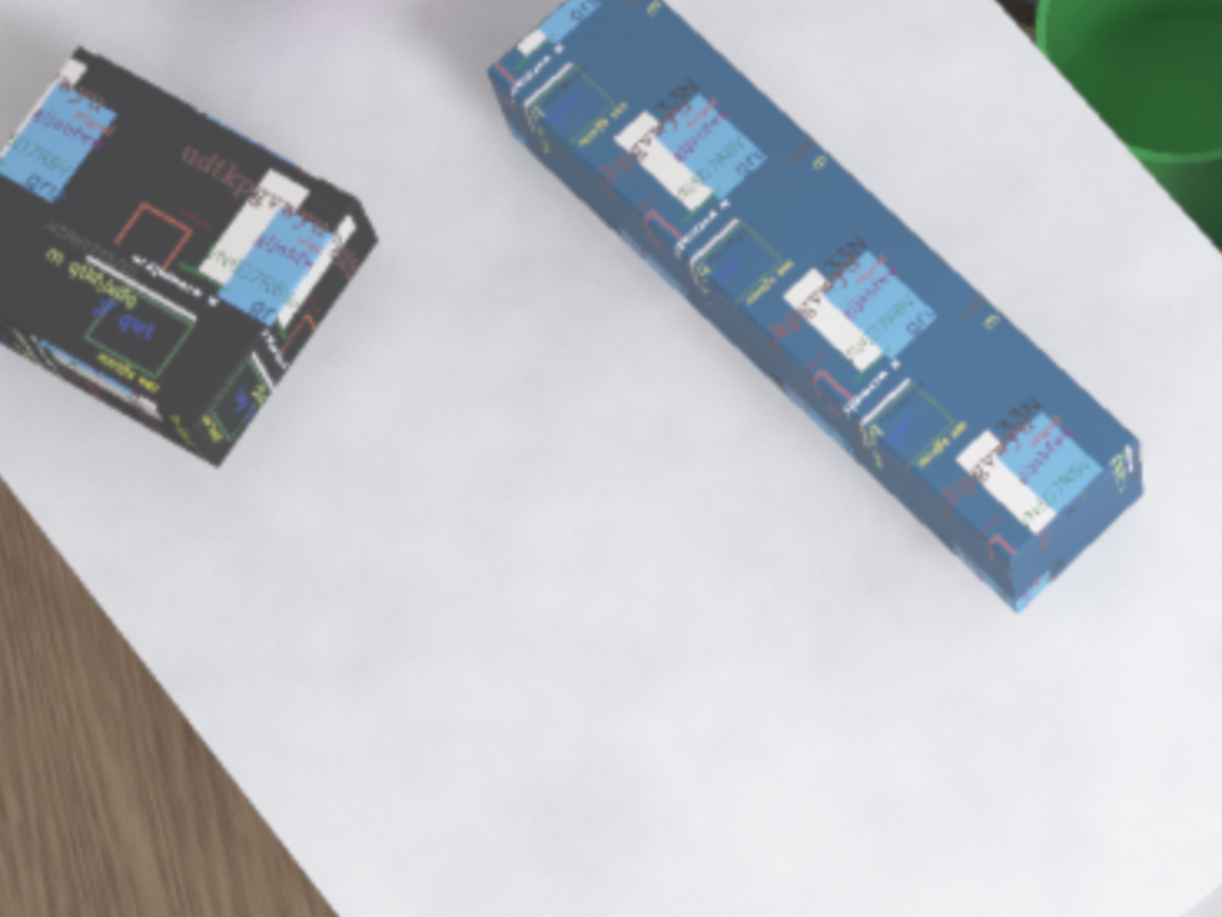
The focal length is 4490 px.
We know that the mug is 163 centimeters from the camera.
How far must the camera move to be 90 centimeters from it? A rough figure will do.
That would be 73 centimeters.
